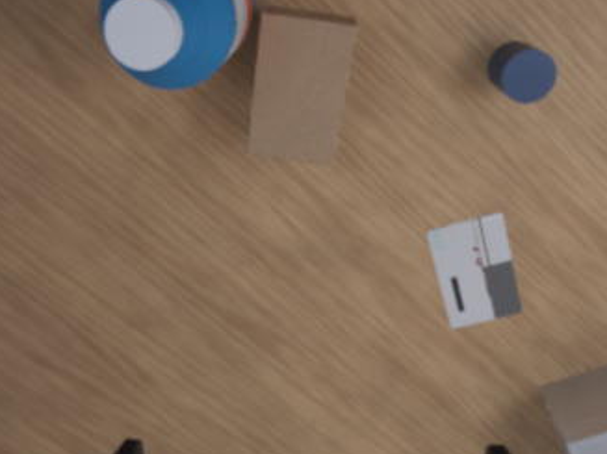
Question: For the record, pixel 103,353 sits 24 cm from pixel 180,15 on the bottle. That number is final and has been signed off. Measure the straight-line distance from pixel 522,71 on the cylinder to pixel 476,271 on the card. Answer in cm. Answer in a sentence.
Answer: I get 11.5 cm.

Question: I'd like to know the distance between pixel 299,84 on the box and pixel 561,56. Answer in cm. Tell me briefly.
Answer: 12.7 cm

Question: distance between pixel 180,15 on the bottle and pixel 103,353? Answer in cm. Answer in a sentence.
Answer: I get 24 cm.

